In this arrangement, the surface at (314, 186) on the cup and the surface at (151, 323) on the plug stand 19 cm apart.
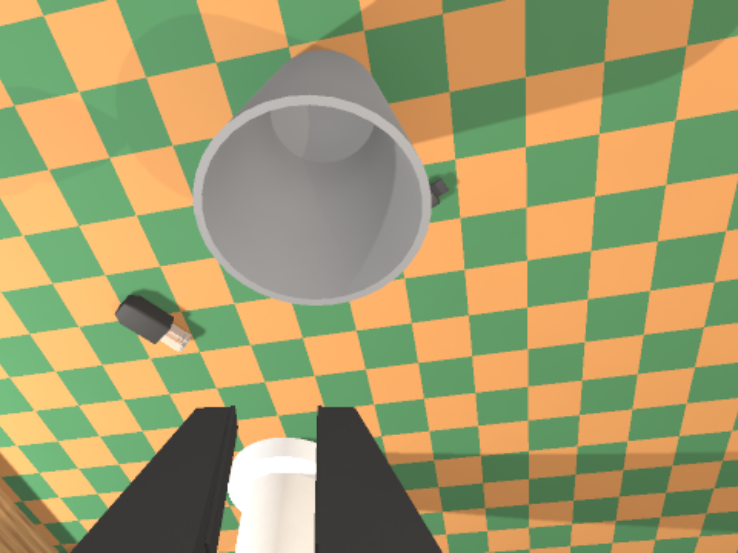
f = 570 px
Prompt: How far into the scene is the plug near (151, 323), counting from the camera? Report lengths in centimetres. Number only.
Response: 44.6

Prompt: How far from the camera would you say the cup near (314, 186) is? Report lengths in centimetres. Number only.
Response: 36

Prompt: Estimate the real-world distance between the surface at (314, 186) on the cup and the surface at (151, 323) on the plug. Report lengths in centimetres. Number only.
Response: 19

